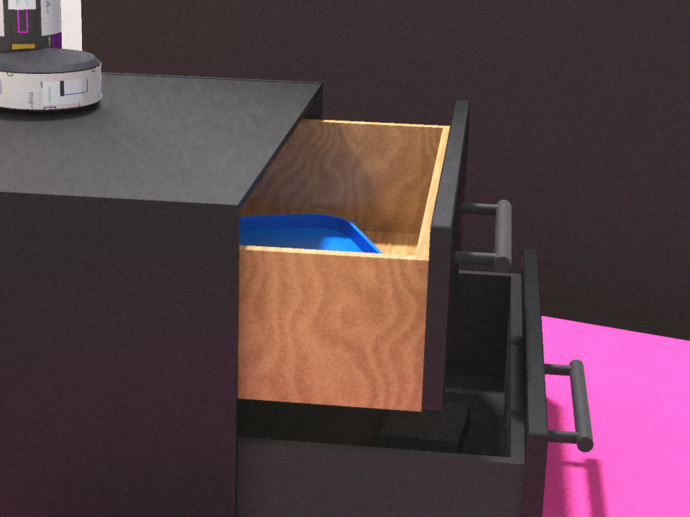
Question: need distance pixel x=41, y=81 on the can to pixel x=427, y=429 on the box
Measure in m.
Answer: 0.368 meters

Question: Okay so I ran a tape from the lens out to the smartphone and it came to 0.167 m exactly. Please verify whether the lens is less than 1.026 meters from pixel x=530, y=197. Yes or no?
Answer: No

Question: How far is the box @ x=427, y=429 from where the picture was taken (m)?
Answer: 1.057 meters

